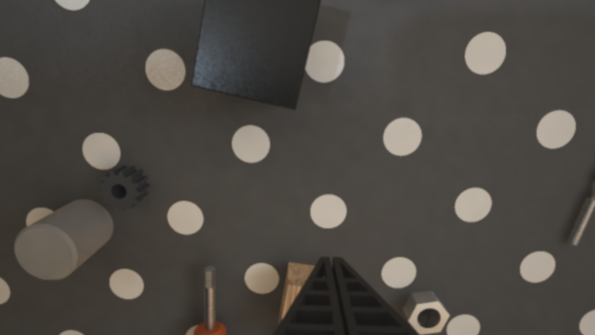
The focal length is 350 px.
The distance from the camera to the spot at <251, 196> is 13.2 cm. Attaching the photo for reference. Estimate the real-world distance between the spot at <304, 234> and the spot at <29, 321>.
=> It comes to 12.2 cm.
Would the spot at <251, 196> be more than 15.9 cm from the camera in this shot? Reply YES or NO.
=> NO
